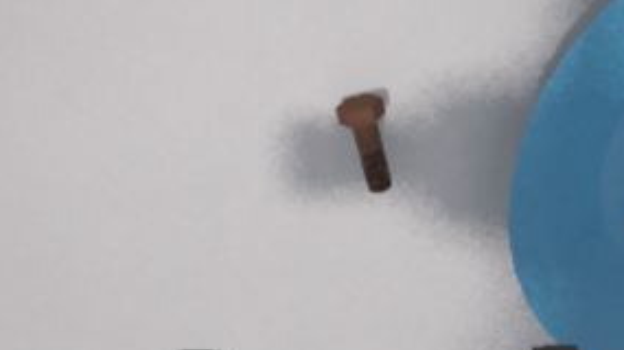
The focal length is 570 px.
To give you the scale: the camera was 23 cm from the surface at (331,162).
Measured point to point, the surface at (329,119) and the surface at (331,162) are 2 cm apart.
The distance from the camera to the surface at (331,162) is 23 cm.
